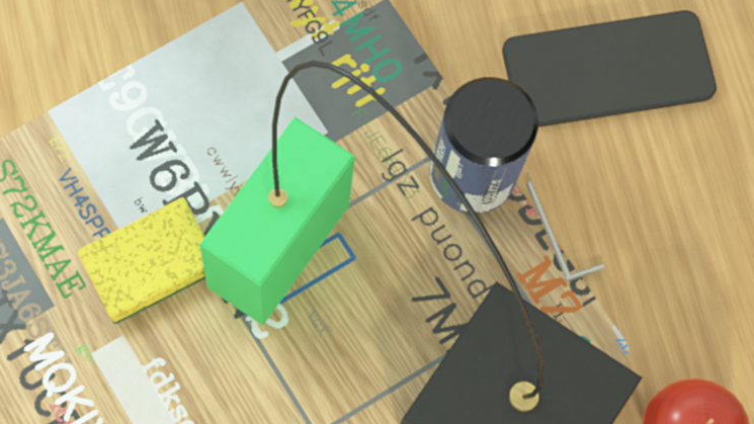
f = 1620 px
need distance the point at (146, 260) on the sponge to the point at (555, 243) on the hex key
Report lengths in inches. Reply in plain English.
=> Around 12.1 in, point to point.
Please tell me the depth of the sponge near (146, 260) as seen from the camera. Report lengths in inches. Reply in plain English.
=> 47 in from the camera.
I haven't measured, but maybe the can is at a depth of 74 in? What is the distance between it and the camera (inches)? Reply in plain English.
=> Roughly 43.9 in from the viewpoint.
